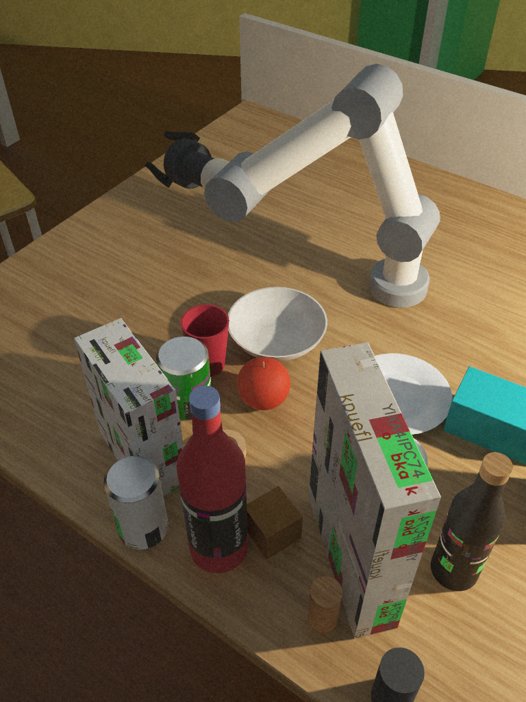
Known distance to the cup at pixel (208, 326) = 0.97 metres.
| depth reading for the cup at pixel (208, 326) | 0.97 metres |
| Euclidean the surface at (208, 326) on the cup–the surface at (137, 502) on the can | 0.312 metres |
